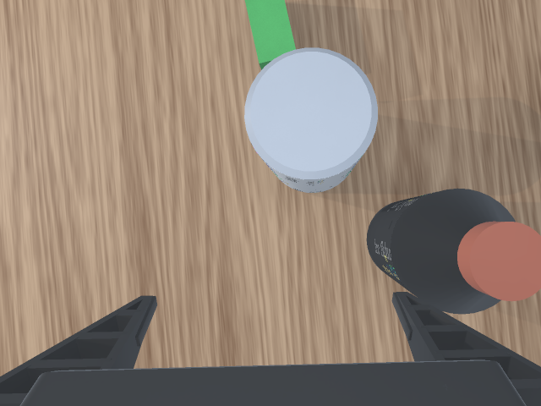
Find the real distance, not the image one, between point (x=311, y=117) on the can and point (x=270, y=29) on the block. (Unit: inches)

4 in

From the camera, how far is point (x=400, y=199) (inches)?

12 in

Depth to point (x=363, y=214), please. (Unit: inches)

12 in

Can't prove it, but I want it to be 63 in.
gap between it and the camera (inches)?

12 in

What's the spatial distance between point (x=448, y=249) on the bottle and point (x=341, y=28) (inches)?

9 in

